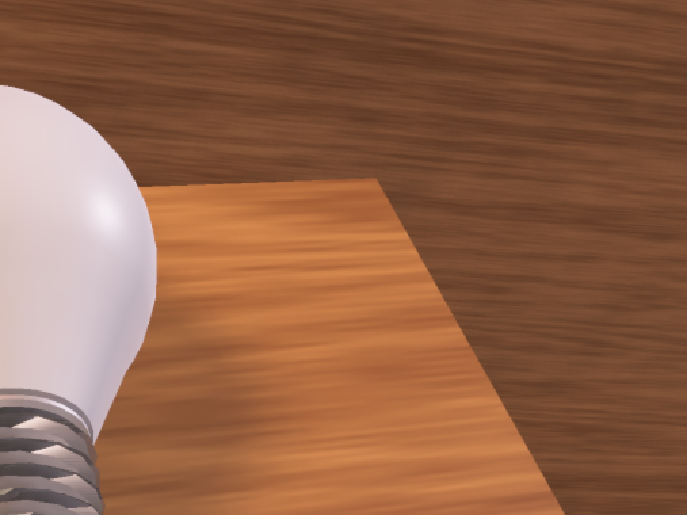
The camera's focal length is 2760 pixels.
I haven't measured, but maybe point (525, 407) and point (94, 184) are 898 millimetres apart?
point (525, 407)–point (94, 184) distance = 639 millimetres
